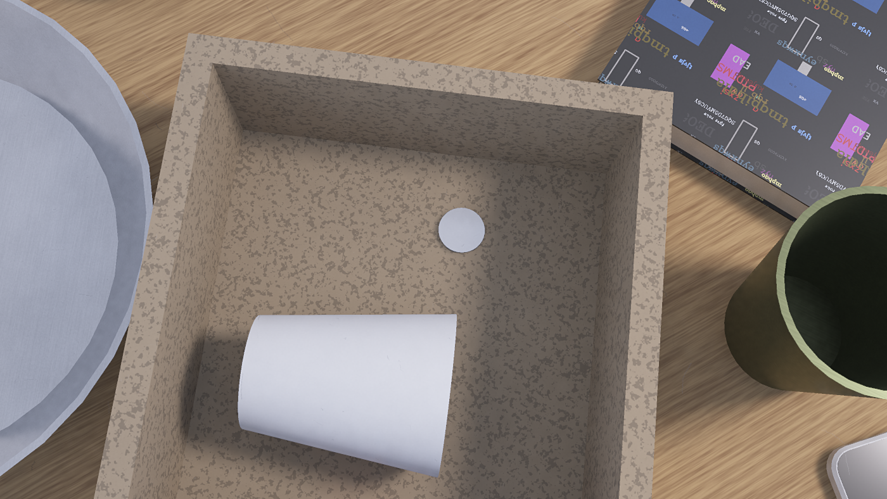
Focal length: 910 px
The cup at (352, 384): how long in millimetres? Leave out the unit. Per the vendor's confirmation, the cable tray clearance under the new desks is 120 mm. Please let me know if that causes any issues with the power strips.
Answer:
82
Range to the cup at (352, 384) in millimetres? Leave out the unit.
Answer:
348
